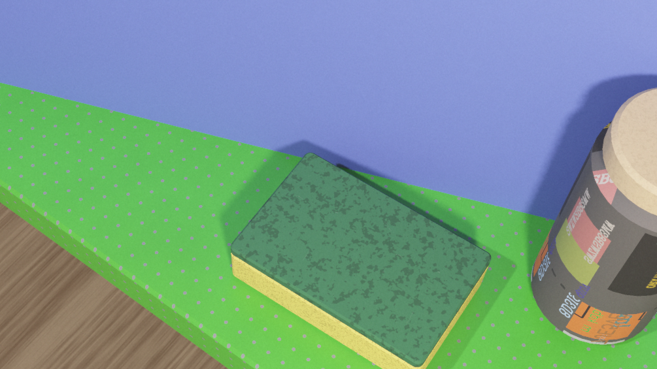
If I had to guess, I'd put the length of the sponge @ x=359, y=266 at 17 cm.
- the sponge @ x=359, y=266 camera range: 45 cm
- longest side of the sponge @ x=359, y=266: 11 cm
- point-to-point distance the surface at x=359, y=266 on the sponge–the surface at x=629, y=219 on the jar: 13 cm
